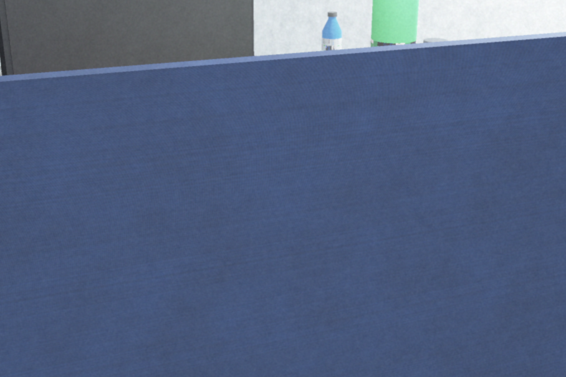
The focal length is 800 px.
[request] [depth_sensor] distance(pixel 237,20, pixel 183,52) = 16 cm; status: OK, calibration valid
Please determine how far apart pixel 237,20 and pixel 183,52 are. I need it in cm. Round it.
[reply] 16
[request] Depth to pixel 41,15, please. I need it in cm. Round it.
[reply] 90
